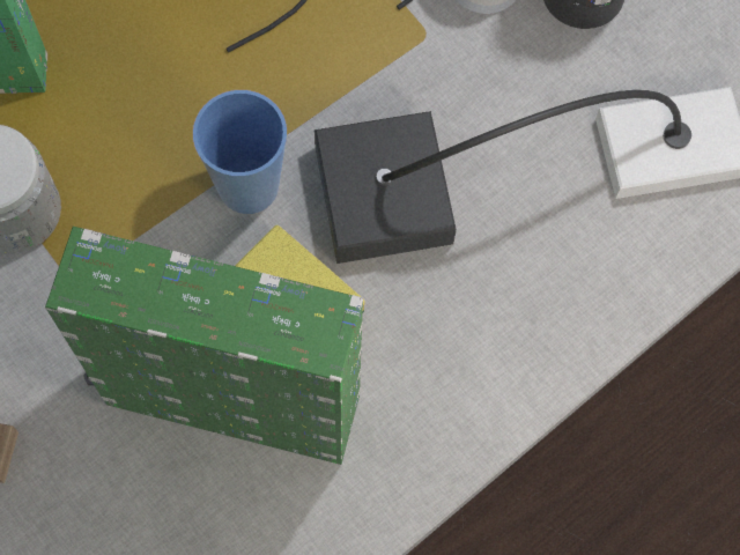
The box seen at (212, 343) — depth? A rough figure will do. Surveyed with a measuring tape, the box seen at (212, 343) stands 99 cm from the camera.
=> 99 cm, as you mentioned.
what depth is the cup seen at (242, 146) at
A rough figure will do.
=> That's 130 cm.
